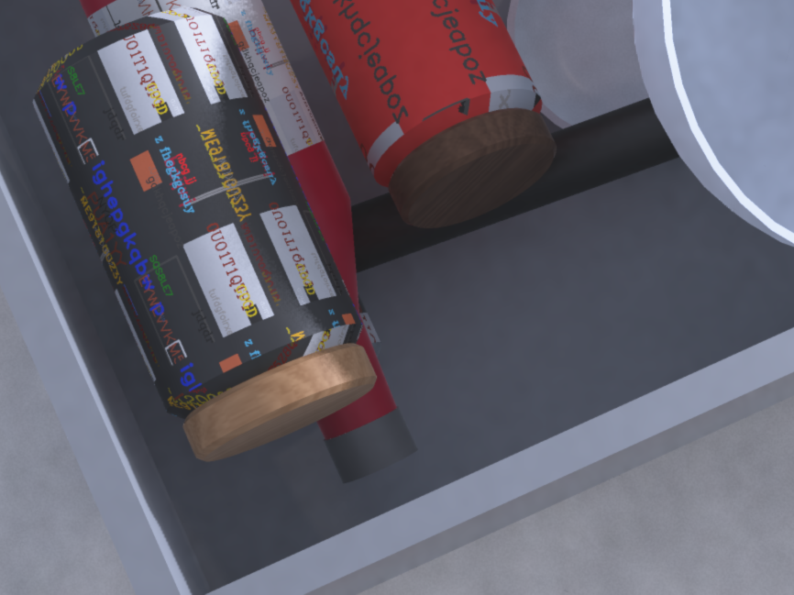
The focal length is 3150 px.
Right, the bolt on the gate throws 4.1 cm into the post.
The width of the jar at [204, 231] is 7.1 cm.
